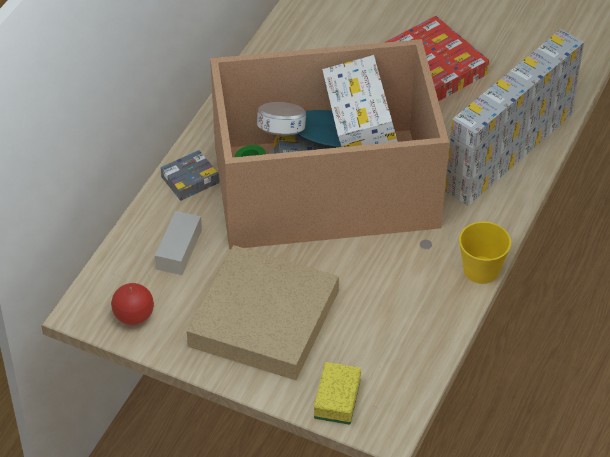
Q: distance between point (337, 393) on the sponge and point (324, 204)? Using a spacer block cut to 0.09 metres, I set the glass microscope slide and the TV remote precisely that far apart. Close to 0.36 metres.
